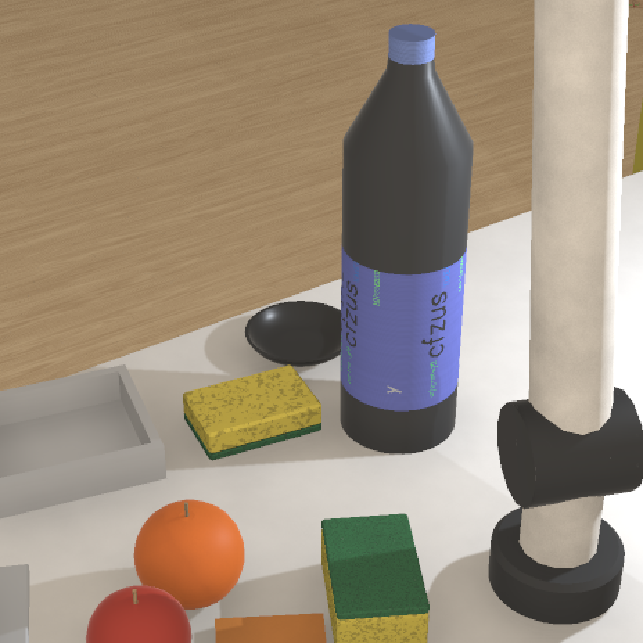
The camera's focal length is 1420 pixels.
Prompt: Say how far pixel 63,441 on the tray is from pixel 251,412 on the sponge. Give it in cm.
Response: 14.2

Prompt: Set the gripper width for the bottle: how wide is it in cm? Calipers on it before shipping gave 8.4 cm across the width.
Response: 8.4

